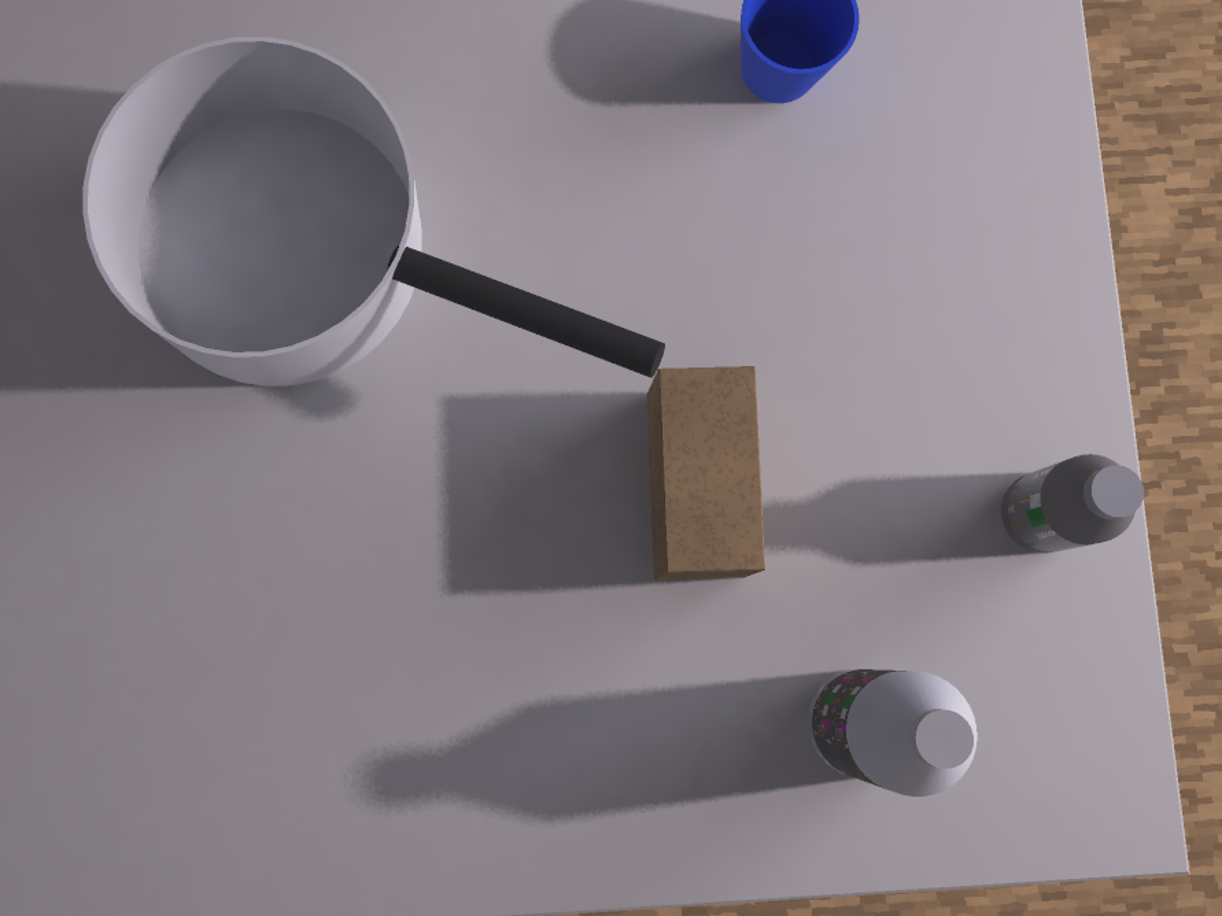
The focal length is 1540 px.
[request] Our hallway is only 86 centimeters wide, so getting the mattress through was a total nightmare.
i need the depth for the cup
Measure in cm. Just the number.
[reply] 105.1
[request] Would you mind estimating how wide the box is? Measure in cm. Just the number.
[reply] 6.6
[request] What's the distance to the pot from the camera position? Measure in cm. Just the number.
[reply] 103.9
